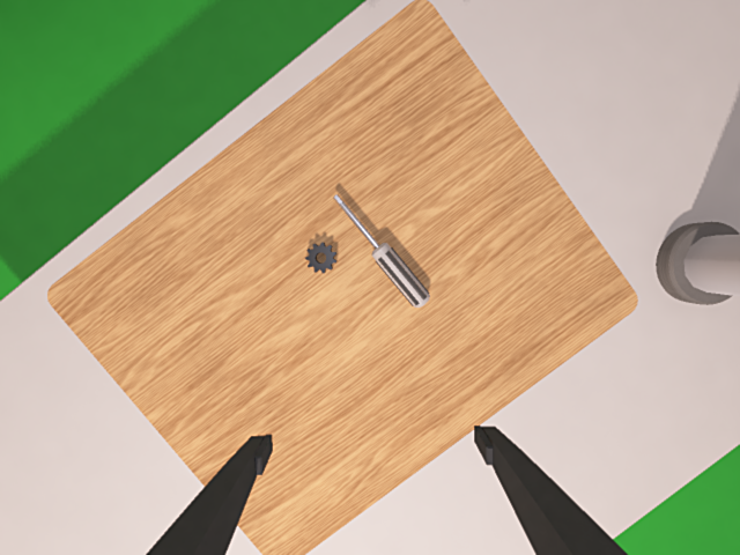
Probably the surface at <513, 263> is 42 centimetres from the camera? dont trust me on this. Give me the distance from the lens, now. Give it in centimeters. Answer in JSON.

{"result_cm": 41.1}

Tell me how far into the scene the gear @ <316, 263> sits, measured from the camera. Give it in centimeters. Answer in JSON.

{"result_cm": 39.5}

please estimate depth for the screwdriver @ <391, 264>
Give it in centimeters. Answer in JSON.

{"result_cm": 38.6}

